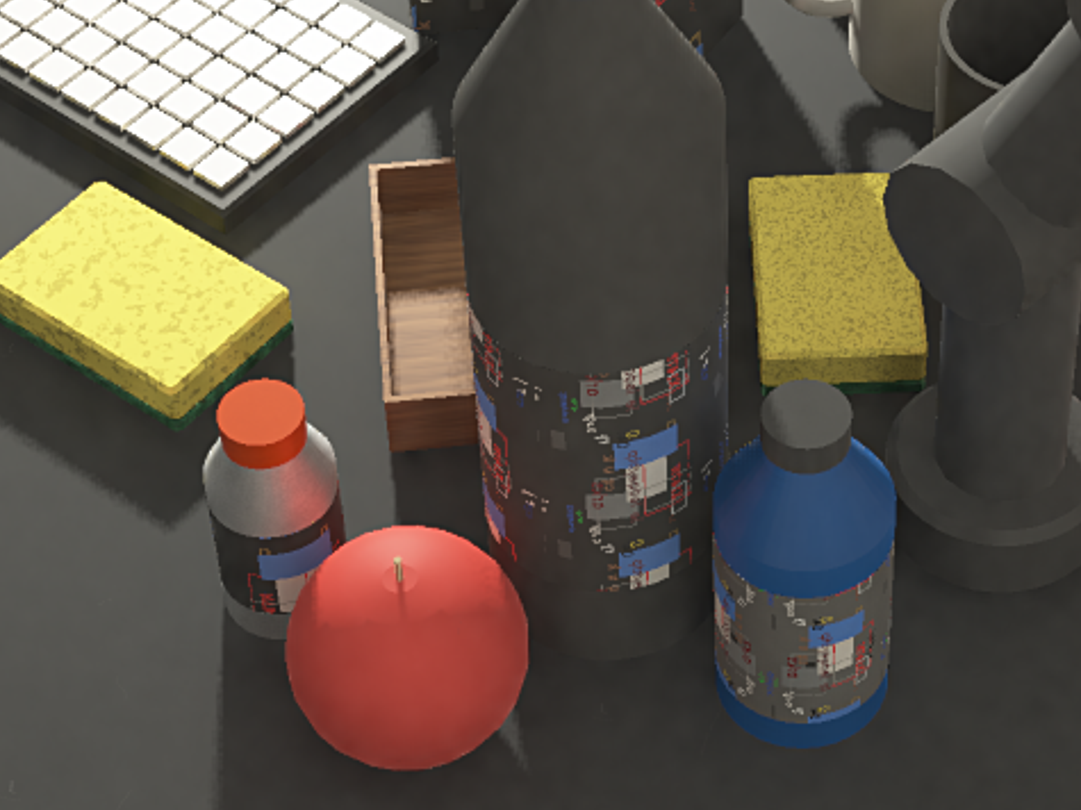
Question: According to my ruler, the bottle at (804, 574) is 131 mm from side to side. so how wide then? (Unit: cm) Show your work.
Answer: Physical size = 13.1 cm (as stated)
Answer: 13.1 cm
